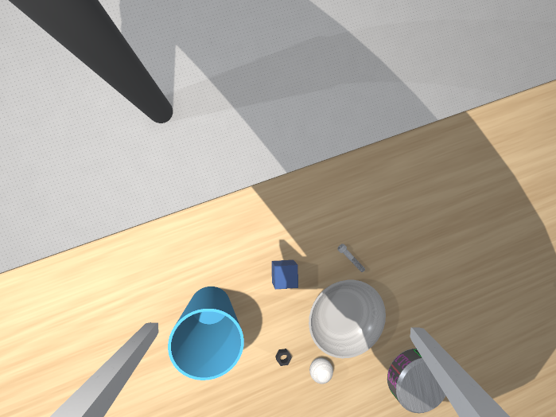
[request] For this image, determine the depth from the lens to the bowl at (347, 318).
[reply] About 19.1 inches from the camera.
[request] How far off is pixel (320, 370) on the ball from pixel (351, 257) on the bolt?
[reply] Roughly 6.3 inches in a straight line.
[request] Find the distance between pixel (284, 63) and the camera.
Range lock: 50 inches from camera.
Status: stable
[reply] The depth is 50 inches.
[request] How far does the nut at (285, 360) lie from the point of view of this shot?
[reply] The depth is 18.7 inches.
